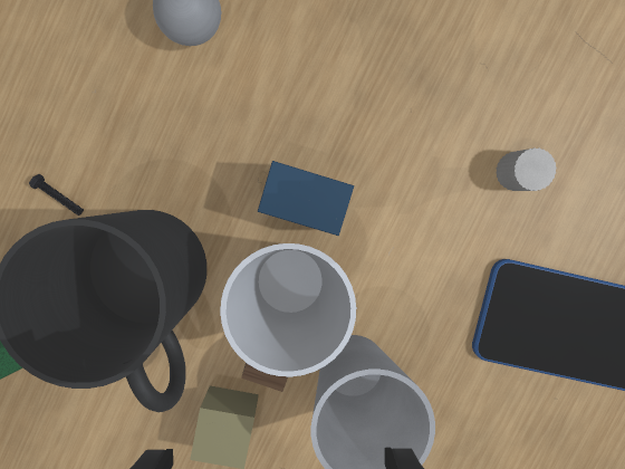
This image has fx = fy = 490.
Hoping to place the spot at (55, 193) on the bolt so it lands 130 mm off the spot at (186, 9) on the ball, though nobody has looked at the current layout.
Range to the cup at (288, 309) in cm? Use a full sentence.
The camera sees the cup at (288, 309) at a depth of 34.4 centimeters.
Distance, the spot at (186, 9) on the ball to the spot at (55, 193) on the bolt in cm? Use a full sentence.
The Euclidean distance from the spot at (186, 9) on the ball to the spot at (55, 193) on the bolt measures 15 centimeters.
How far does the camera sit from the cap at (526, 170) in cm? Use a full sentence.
The camera sees the cap at (526, 170) at a depth of 31.6 centimeters.
